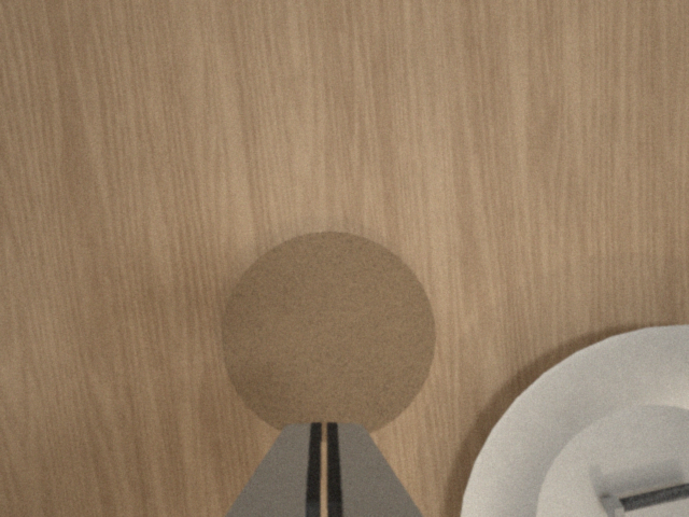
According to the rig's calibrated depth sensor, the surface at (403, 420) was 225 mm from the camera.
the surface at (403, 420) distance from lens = 225 mm
